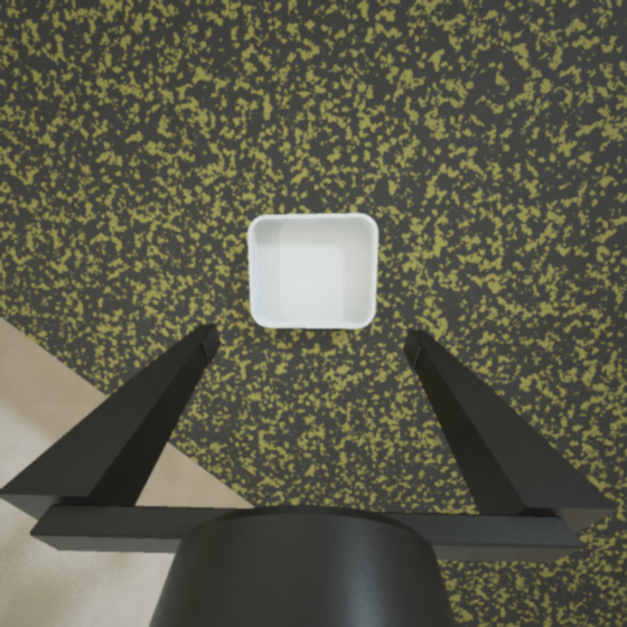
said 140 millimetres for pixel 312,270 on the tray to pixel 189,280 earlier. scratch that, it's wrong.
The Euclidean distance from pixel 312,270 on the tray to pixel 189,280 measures 118 millimetres.
